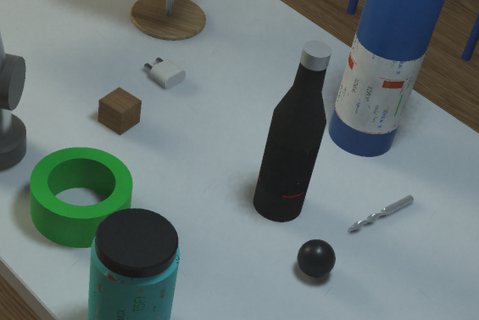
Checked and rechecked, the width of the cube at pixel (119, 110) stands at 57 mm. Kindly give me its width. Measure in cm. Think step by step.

Physical span = 5.7 cm (as stated)
Answer: 5.7 cm
